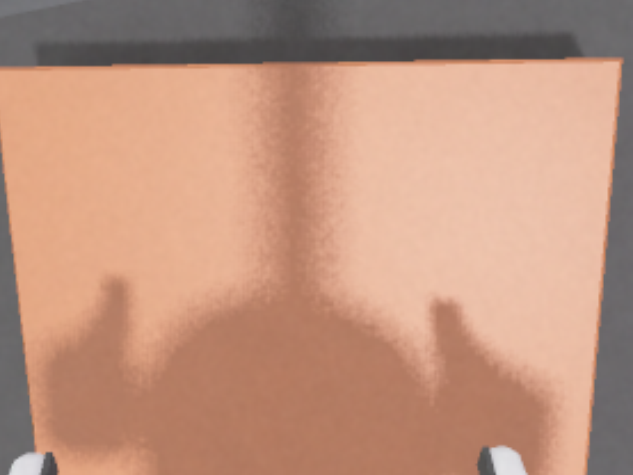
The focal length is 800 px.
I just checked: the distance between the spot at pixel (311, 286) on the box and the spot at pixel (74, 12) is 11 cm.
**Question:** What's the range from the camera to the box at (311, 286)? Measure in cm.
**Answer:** 20.3 cm

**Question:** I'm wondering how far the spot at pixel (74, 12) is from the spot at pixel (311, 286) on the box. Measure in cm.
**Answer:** 11 cm

